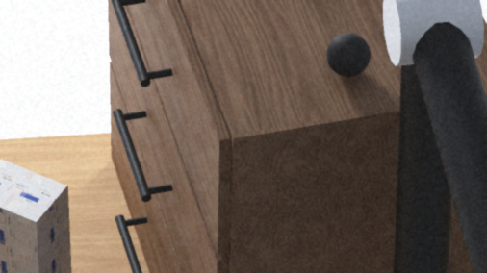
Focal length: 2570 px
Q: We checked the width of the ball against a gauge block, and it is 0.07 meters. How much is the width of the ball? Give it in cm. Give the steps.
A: Physical size: about 7.0 cm, as given
No estimate is needed, so the answer is 7.0 cm.
